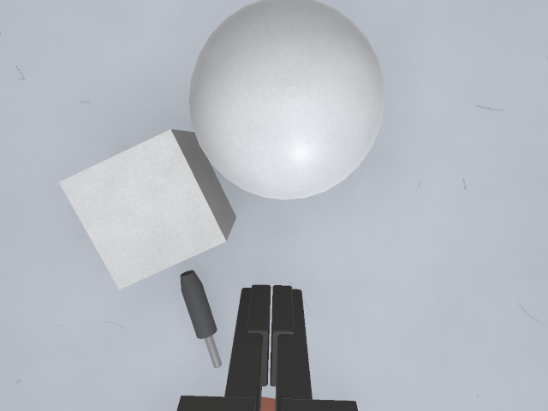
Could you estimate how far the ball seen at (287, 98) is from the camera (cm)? 10 centimeters
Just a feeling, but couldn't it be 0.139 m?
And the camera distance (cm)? 10 centimeters
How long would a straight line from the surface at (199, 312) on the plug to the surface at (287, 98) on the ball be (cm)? 11.1 centimeters
